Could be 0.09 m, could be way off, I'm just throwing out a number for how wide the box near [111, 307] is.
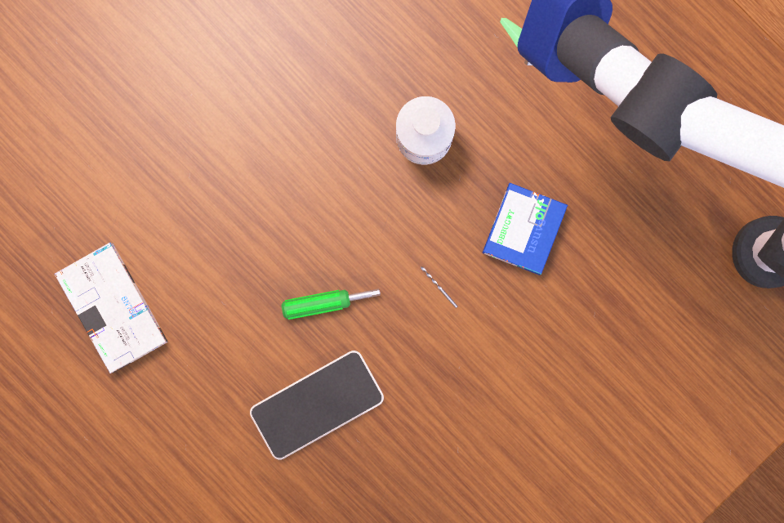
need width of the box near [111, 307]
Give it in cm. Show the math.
Depth: about 190.6 cm
Opposite edges: (83, 323), (139, 291)
Size in the image = sqrt((139 - 83)^2 + (323 - 291)^2) = 64 px
Focal length: about 1670 px
Actual size = depth * size in the image / focal length = 190.6 * 64 / 1670 = 7.3 cm
